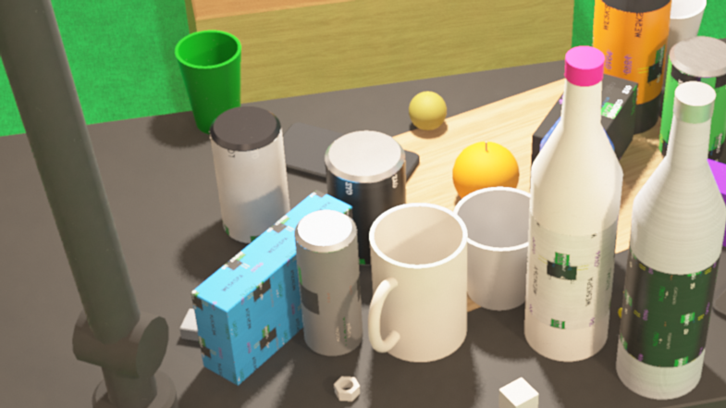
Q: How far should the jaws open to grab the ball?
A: 4 cm
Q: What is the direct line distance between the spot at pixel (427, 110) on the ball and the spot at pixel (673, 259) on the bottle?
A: 45 cm
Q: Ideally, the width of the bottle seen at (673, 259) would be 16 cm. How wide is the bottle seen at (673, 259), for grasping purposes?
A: 7 cm
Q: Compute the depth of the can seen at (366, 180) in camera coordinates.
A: 139 cm
